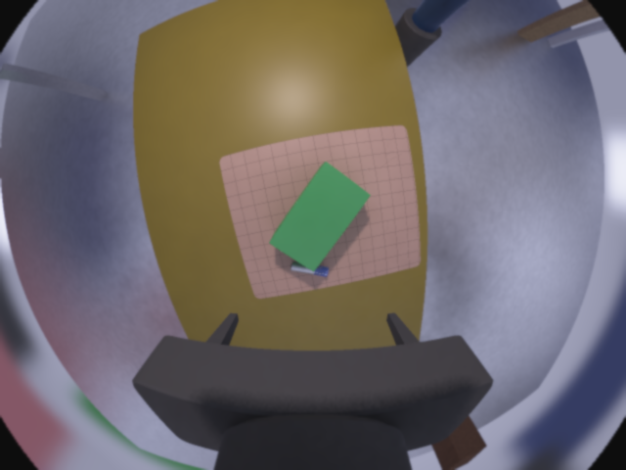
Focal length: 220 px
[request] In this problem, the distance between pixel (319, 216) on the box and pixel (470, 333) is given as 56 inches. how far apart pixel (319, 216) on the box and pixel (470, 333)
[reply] 56 inches
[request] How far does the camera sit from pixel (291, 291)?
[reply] about 12 inches
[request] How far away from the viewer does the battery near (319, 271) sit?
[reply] about 11.2 inches
